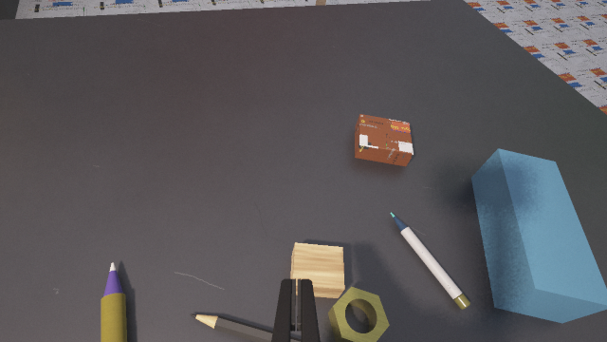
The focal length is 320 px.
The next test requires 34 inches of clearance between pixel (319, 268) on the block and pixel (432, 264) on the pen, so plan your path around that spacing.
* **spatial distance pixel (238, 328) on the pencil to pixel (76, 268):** 5 inches
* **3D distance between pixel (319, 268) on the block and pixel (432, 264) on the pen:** 4 inches
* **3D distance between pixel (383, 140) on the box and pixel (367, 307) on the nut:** 7 inches
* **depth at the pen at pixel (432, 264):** 12 inches
